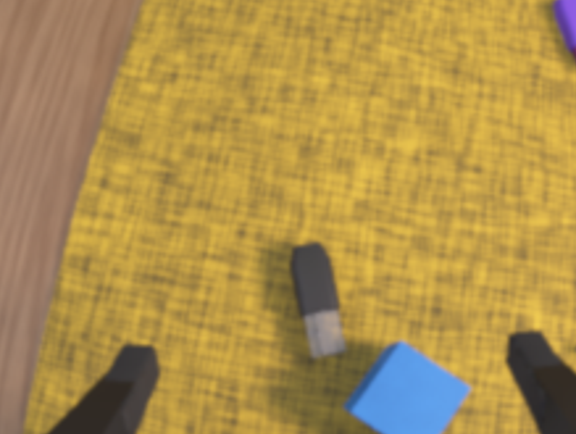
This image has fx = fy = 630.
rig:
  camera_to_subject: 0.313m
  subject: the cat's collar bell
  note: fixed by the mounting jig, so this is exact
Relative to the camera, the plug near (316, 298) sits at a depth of 0.218m.
